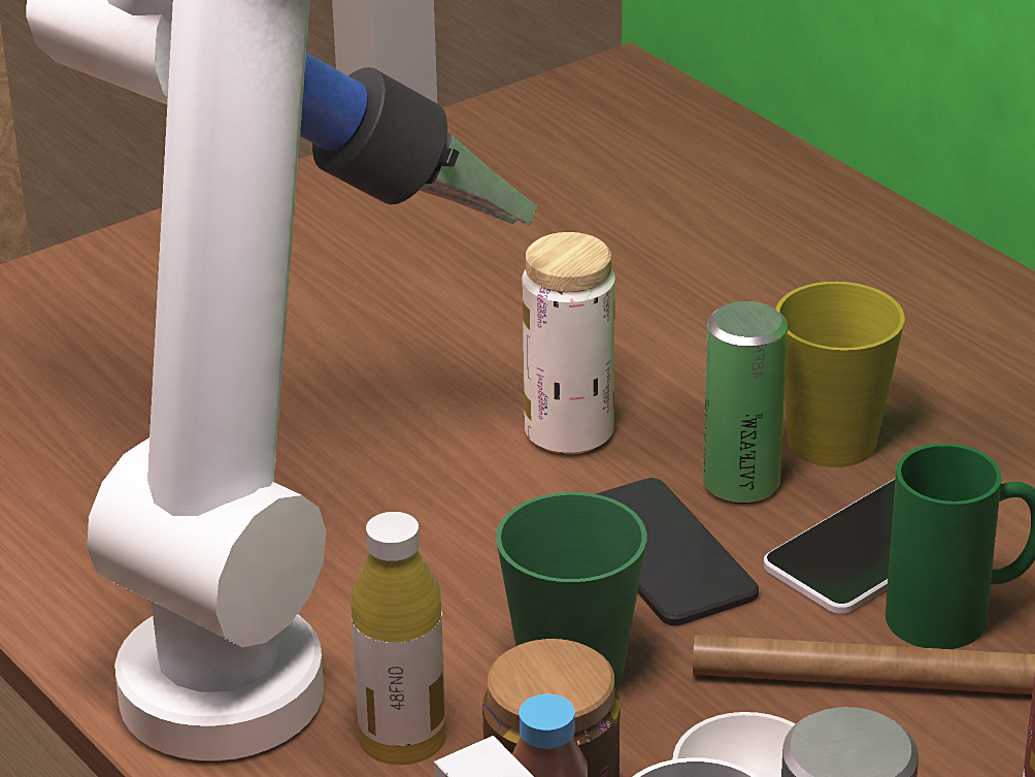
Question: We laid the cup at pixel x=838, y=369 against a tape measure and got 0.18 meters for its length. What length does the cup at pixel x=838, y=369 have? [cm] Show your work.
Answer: True size = 18.0 cm (your figure)
So the length is 18.0 cm.
